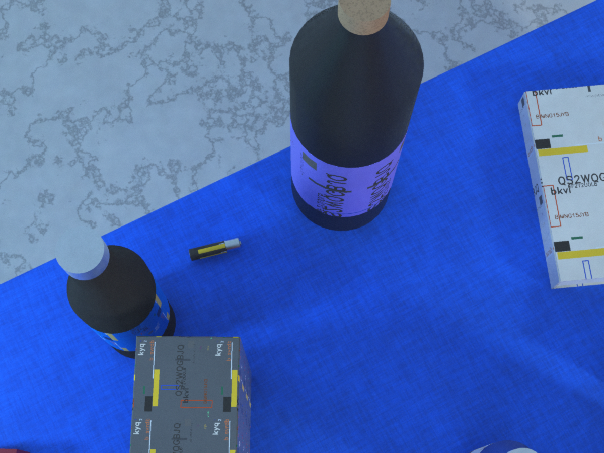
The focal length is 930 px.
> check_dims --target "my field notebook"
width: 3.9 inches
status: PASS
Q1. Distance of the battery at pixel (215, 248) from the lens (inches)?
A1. 31.4

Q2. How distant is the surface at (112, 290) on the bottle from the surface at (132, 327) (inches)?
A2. 2.4

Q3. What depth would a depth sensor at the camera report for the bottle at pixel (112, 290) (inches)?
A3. 24.3

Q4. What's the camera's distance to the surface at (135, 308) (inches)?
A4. 25.3

